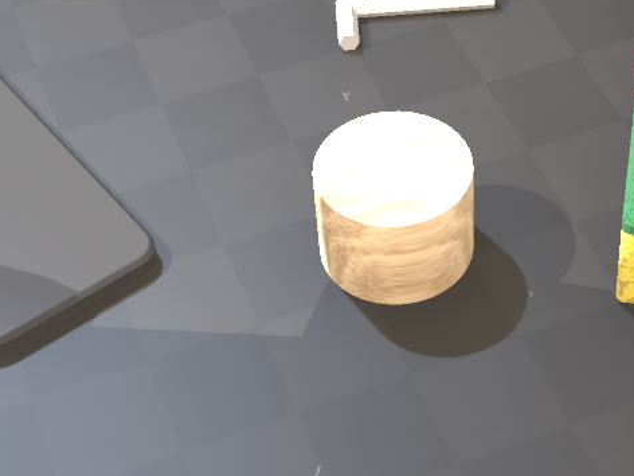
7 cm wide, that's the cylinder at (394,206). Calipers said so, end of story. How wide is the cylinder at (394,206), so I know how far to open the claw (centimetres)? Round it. 7 cm.
